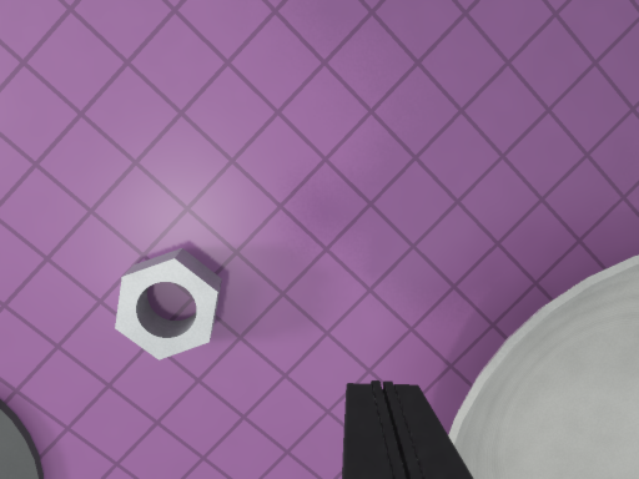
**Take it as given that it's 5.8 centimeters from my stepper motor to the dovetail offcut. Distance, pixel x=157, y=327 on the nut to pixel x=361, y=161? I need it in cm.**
9.5 centimeters

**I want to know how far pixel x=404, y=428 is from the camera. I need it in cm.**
9.6 centimeters

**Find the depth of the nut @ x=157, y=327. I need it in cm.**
18.5 centimeters

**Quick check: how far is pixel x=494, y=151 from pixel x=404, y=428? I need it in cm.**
13 centimeters

